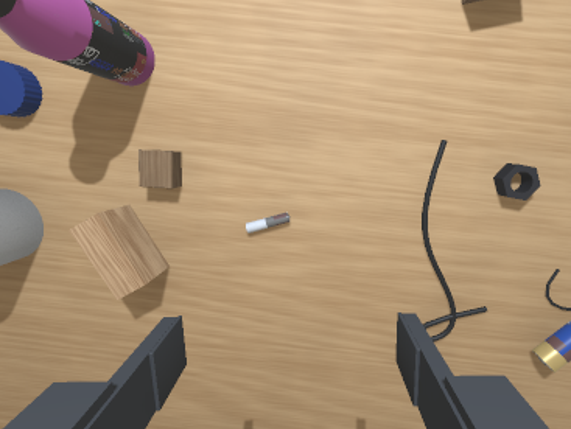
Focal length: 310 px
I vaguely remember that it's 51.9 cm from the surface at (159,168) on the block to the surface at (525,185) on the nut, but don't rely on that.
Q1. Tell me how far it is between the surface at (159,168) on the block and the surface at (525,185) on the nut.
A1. I get 35.2 cm.

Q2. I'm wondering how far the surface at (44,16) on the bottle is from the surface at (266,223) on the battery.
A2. Around 21.5 cm, point to point.

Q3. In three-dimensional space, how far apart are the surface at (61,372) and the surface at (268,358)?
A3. That's roughly 23.9 cm.

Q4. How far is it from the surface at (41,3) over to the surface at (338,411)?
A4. About 44 cm.

